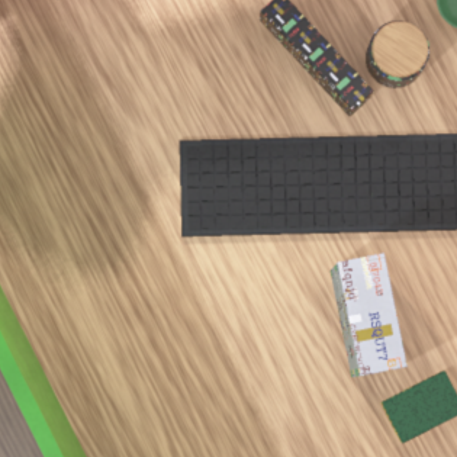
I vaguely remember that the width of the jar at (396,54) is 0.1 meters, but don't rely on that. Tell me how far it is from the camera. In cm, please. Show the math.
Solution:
Physical size ≈ 7.8 cm
Edges: (370, 41), (424, 67)
Apparent size = sqrt((424 - 370)^2 + (67 - 41)^2) = 60 px
Focal length ≈ 2710 px
Distance from the camera = focal length * physical size / apparent size = 2710 * 7.8 / 60 = 352.3 cm
